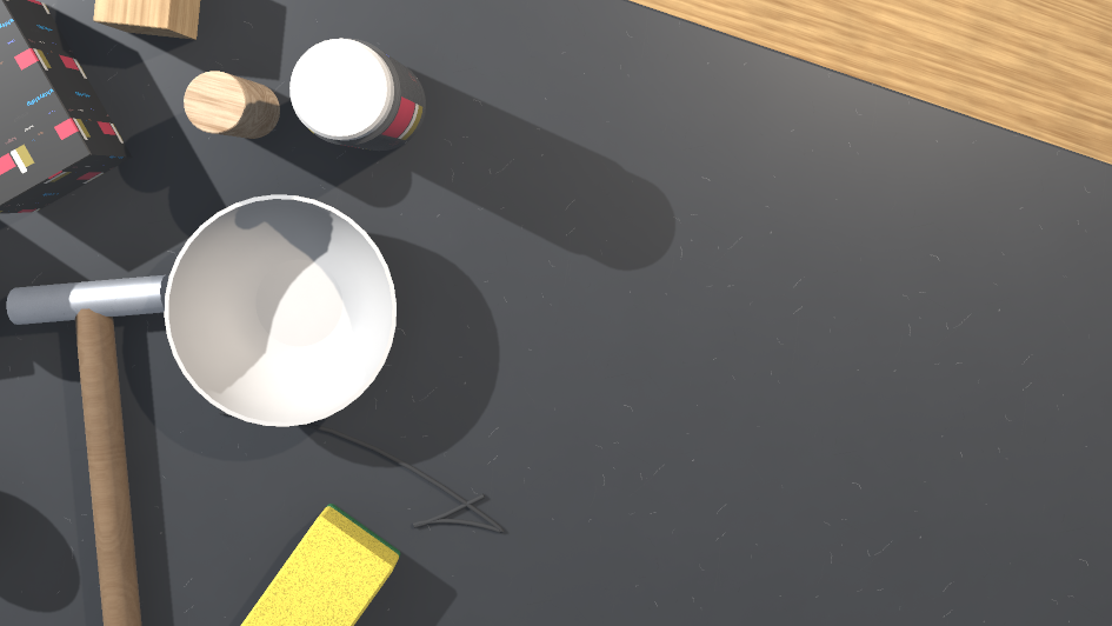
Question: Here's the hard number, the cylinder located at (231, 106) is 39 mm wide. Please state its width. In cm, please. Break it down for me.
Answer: Physical size ≈ 3.9 cm (from the question)
No estimate is needed, so the answer is 3.9 cm.
